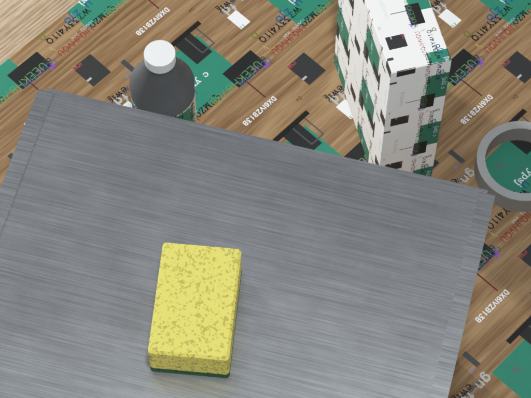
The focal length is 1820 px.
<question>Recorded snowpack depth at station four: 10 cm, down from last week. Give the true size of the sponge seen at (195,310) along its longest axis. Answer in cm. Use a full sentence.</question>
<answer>The longest visible dimension of the sponge seen at (195,310) is 10 cm.</answer>
